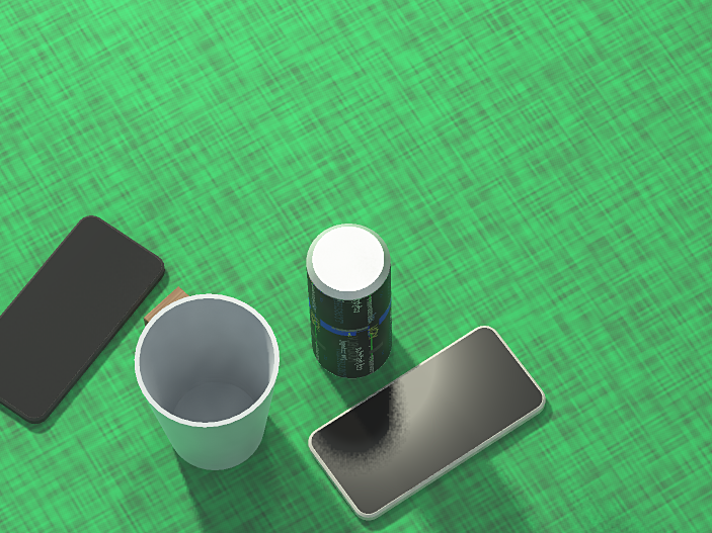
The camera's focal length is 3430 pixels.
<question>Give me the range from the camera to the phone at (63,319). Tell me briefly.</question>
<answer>Maybe 2.27 m.</answer>
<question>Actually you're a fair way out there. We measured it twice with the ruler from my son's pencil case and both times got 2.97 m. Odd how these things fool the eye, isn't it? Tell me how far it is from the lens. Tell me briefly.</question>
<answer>It's 2.97 m away.</answer>
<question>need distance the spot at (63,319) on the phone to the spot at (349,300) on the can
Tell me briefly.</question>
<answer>I get 0.3 m.</answer>
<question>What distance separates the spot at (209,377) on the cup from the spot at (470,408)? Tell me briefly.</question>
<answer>I get 0.23 m.</answer>
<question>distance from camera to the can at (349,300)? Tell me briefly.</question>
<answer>That's 2.8 m.</answer>
